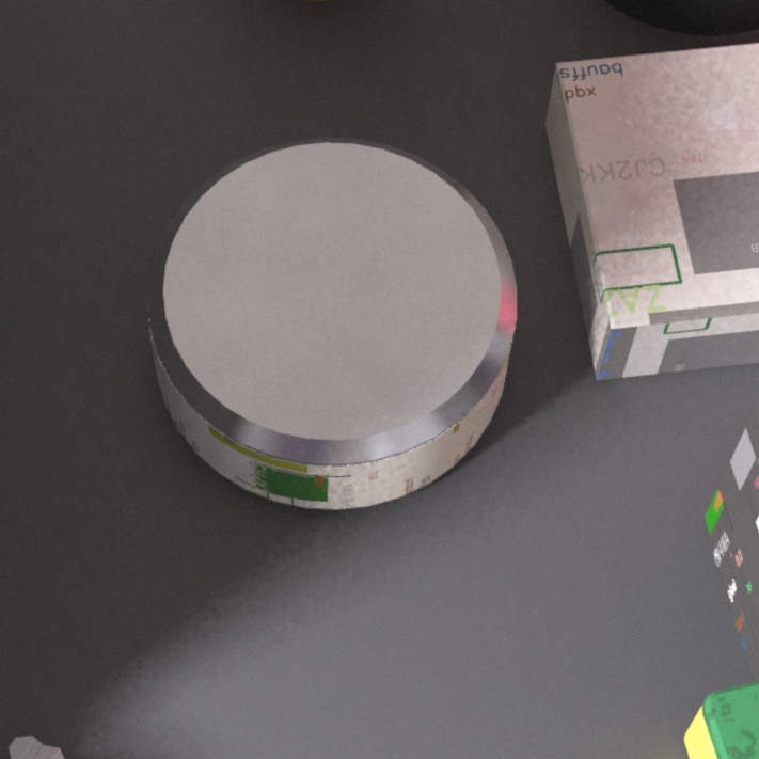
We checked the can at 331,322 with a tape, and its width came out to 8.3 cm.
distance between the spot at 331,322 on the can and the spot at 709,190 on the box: 9.8 cm.
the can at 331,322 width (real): 8.3 cm.
